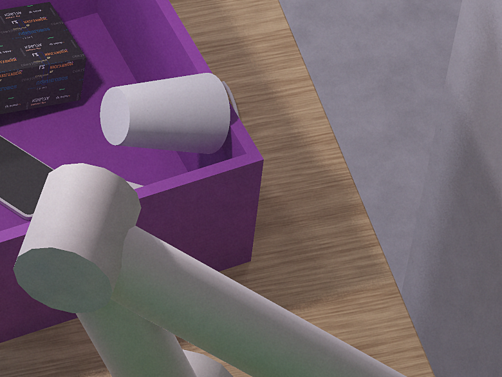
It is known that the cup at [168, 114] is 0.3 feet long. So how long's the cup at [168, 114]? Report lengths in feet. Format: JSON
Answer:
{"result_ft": 0.3}
